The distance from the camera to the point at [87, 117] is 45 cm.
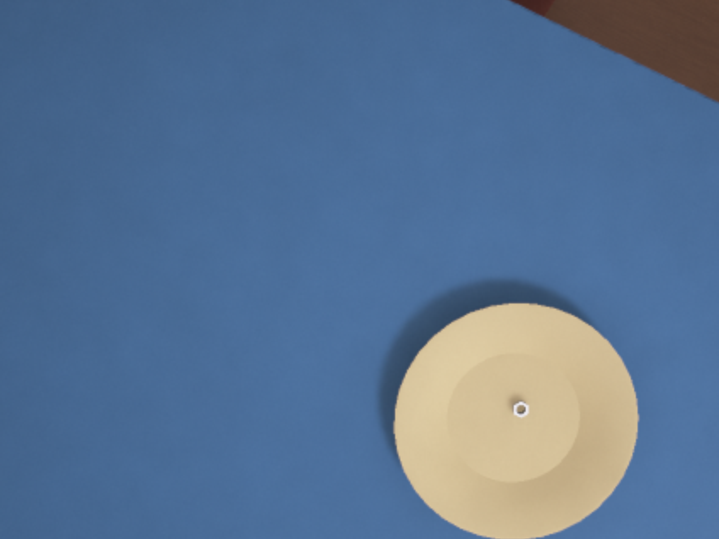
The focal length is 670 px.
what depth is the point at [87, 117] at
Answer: 45 cm.
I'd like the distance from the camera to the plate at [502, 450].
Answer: 43.9 cm.
